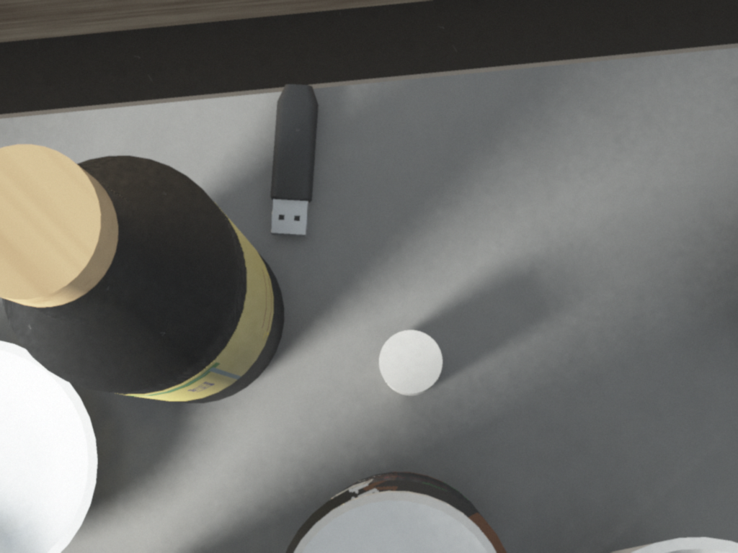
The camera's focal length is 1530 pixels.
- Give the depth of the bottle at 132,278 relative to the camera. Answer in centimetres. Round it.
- 33 cm
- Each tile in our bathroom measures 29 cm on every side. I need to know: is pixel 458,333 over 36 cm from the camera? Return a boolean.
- true
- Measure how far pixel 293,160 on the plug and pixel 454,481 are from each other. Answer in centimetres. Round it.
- 12 cm
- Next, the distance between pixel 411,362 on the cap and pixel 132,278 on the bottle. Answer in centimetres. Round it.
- 17 cm
